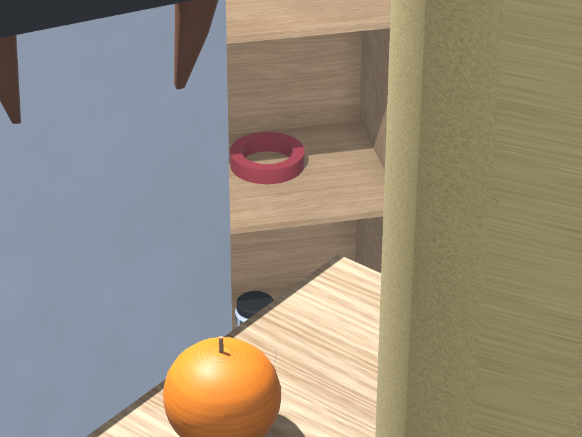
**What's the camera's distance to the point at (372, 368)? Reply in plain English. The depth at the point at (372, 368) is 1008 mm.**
Relative to the camera, the point at (372, 368) sits at a depth of 1008 mm.

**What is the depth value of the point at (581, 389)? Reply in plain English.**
The camera sees the point at (581, 389) at a depth of 298 mm.

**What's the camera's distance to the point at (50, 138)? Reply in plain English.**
The distance from the camera to the point at (50, 138) is 1001 mm.

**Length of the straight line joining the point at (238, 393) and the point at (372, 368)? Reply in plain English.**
Measured in 3D, the distance from the point at (238, 393) to the point at (372, 368) is 128 mm.

